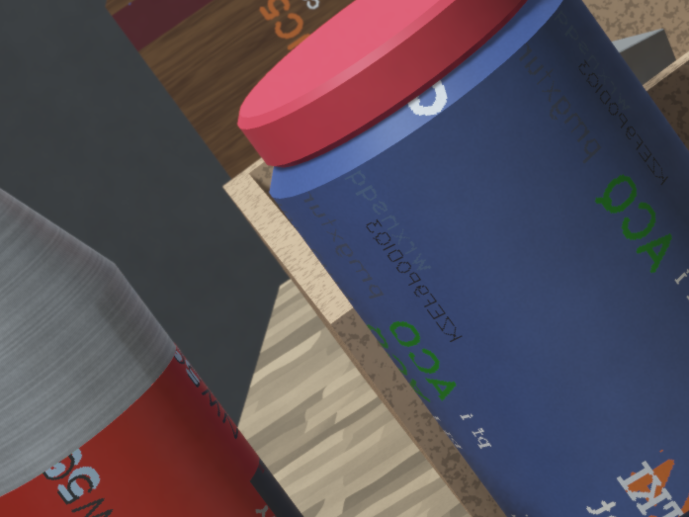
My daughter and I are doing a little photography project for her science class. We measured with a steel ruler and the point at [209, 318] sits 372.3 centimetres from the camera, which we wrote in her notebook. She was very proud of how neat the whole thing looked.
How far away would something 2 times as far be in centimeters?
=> 744.6 centimetres
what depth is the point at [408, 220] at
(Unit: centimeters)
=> about 117.6 centimetres
